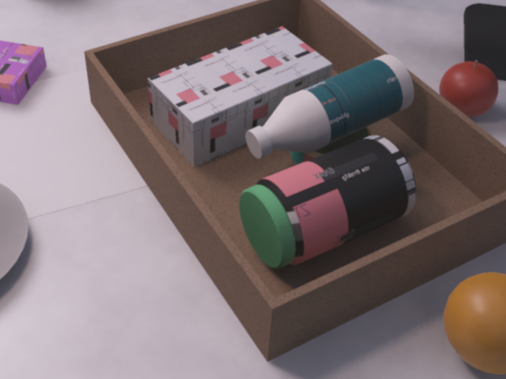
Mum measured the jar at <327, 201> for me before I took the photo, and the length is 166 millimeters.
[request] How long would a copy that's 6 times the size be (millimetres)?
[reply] 996
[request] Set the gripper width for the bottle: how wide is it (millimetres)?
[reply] 61
